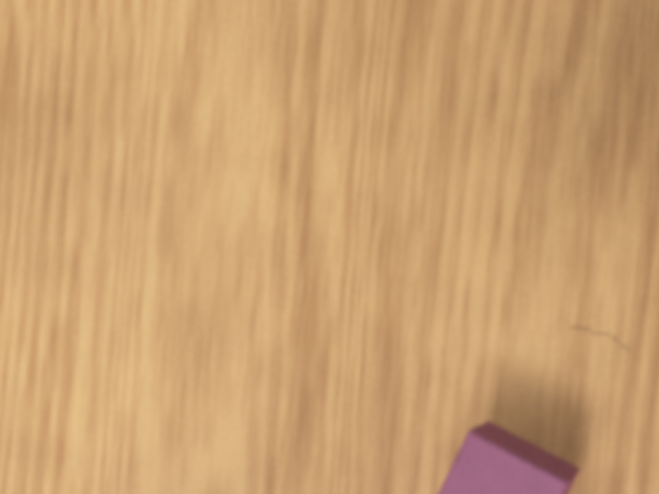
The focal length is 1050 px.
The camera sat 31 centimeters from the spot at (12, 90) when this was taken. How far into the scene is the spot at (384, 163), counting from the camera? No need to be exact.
27 centimeters.

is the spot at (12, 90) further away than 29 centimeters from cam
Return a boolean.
True

